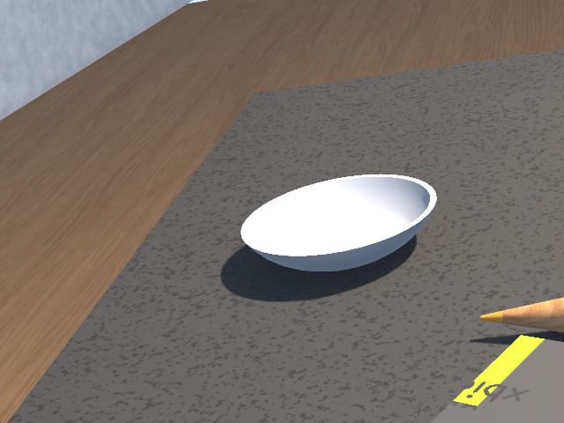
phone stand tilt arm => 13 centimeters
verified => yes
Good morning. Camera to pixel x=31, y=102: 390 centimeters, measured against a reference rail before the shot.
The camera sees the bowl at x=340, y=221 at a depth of 56 centimeters.
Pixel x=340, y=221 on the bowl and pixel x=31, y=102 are 346 centimeters apart.
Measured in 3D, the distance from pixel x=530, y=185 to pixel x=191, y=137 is 265 centimeters.
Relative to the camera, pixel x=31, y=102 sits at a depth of 390 centimeters.
